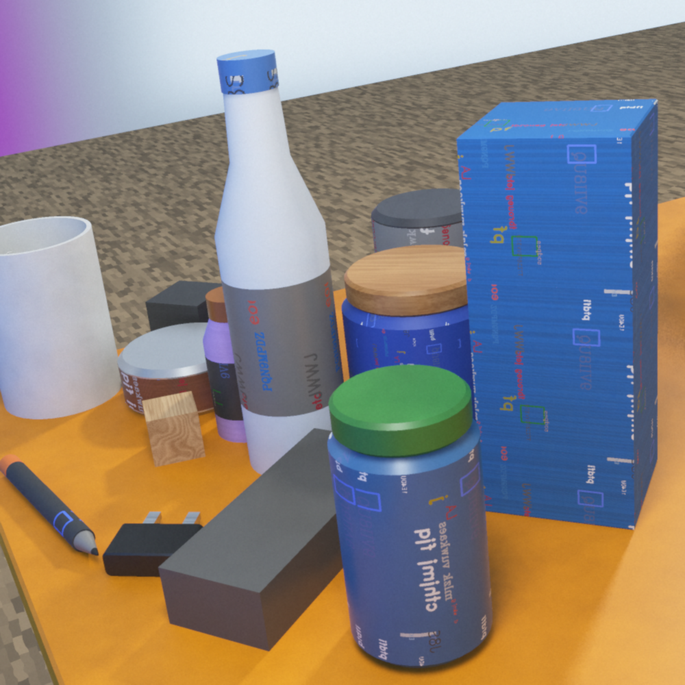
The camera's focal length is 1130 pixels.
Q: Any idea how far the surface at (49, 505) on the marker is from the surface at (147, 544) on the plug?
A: 8.1 cm.
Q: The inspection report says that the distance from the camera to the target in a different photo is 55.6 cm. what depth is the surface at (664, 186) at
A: 347.8 cm.
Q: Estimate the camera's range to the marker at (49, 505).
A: 61.5 cm.
